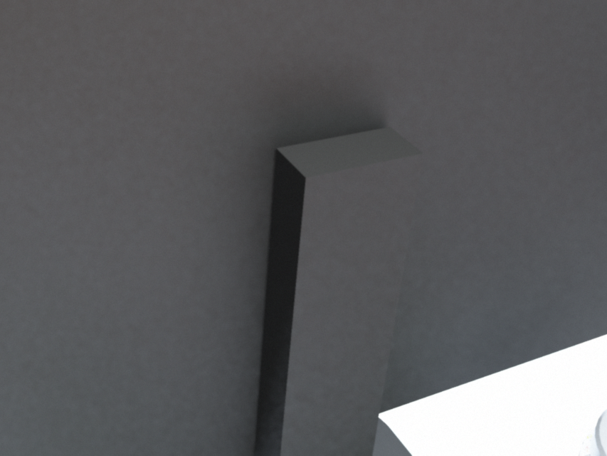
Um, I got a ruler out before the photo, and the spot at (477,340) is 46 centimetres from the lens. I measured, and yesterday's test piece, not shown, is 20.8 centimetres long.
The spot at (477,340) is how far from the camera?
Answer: In camera coordinates, the spot at (477,340) has a depth of 46 centimetres.
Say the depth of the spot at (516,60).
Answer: In camera coordinates, the spot at (516,60) has a depth of 37.1 centimetres.
